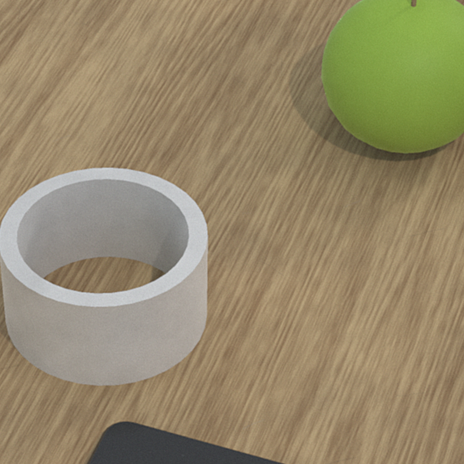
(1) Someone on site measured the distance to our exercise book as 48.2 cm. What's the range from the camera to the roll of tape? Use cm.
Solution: Approximately 75.3 cm
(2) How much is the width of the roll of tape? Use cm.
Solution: Approximately 8.9 cm
